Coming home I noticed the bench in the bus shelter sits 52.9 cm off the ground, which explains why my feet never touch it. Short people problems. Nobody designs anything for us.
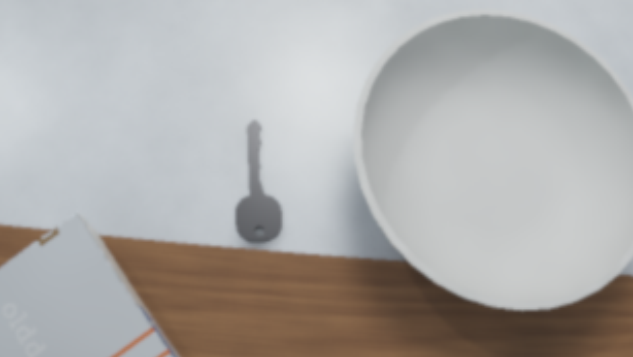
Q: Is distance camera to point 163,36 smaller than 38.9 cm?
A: yes
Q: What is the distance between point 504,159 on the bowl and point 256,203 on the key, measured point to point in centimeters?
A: 11
